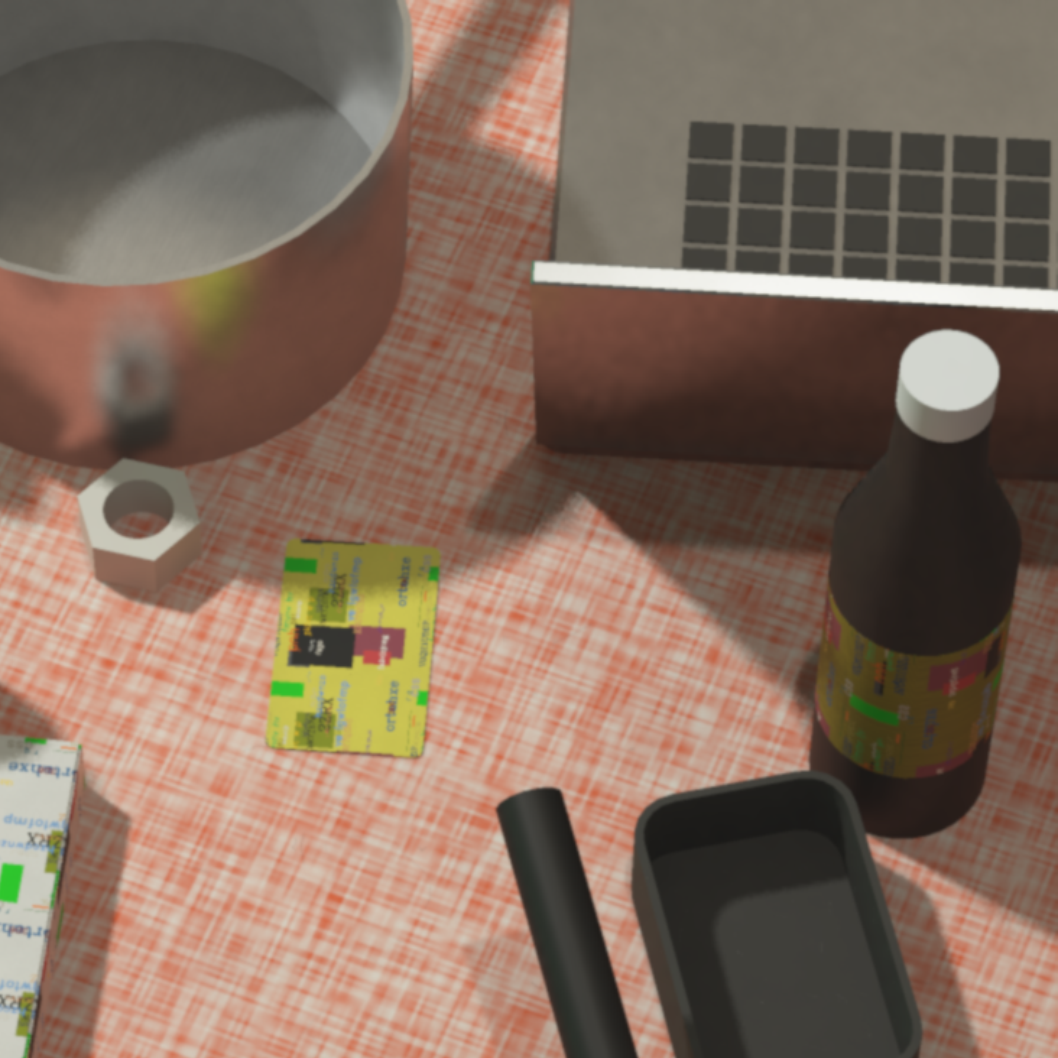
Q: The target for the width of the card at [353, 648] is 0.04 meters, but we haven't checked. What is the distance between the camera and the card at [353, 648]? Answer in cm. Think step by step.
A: Actual size ≈ 5.3 cm
Edge pixels: (277, 640), (431, 655)
Apparent size = sqrt((431 - 277)^2 + (655 - 640)^2) = 155 px
Focal length ≈ 5710 px
Depth = focal length * actual size / apparent size = 5710 * 5.3 / 155 = 195.2 cm
